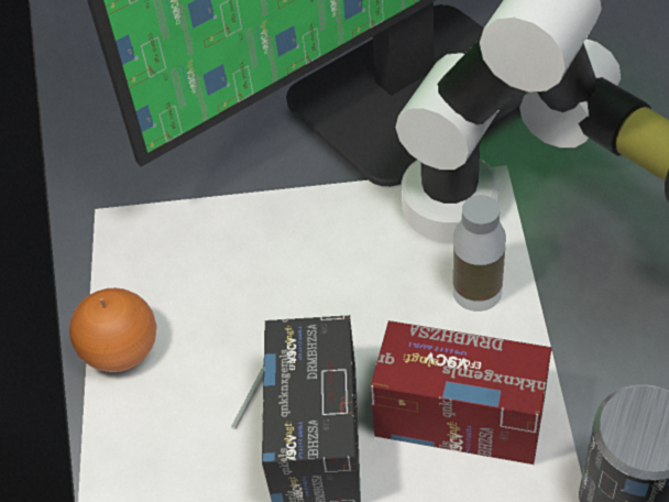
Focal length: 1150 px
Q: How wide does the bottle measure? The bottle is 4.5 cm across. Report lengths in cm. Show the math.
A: Real size = 4.5 cm (your figure)
So the width is 4.5 cm.
